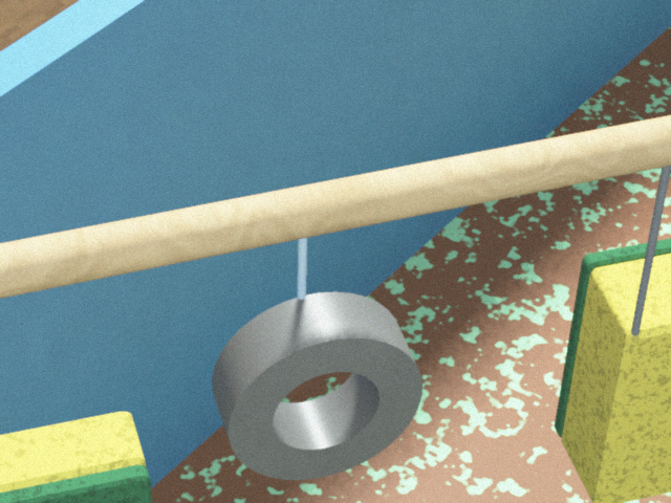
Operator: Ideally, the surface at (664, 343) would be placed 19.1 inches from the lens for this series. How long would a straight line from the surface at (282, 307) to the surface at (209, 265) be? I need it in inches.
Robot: 15.1 inches.
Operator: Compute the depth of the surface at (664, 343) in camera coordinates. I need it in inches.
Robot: 23.6 inches.
